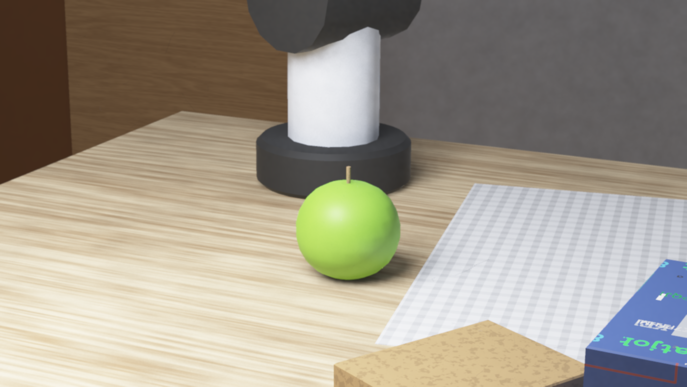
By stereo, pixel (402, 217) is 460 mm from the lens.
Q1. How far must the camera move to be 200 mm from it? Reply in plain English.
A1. That comes to 260 mm.

